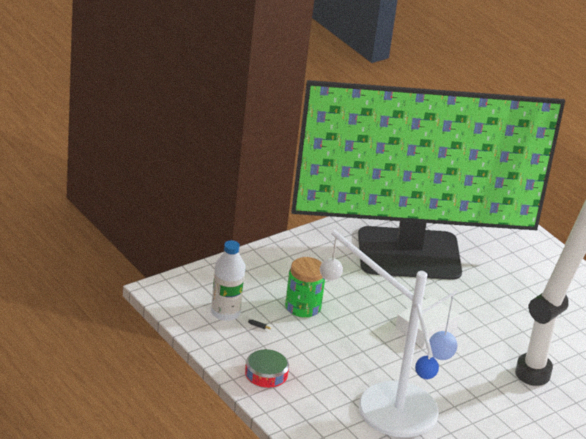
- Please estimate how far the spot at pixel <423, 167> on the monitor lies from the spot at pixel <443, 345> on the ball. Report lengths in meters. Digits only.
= 0.5
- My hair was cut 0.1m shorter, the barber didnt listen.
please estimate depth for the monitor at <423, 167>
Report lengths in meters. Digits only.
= 3.8
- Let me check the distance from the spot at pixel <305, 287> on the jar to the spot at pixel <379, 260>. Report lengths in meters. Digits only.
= 0.3
